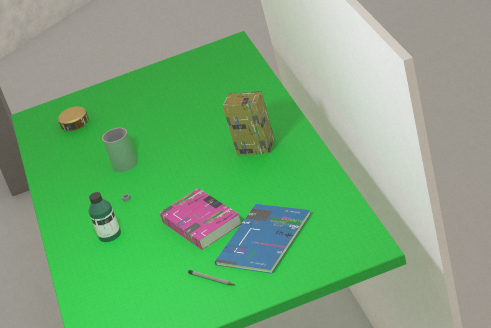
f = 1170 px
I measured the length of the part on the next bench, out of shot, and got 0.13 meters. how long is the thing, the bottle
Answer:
0.13 meters
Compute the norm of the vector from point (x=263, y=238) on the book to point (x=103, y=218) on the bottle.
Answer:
0.41 meters
